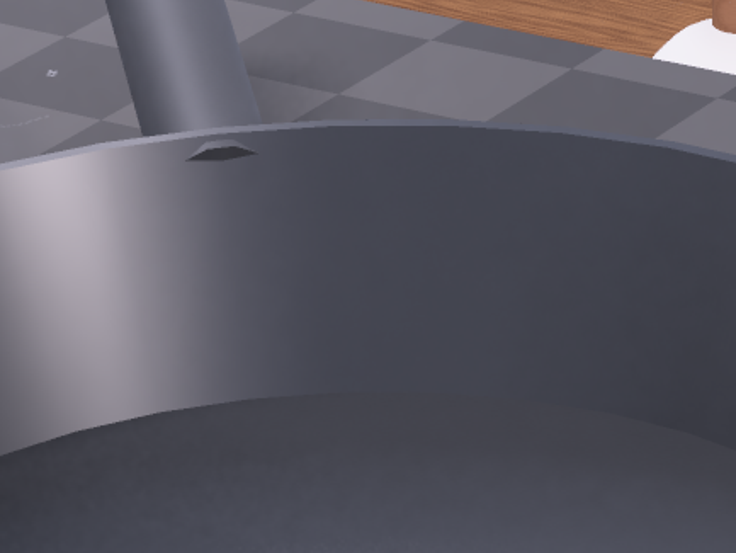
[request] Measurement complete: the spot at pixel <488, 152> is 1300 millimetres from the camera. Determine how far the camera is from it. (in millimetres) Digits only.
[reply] 1300
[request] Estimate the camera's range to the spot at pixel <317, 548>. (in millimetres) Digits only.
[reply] 1223
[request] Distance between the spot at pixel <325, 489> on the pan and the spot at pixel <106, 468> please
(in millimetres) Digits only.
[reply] 52
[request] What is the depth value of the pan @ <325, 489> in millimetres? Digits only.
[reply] 1250
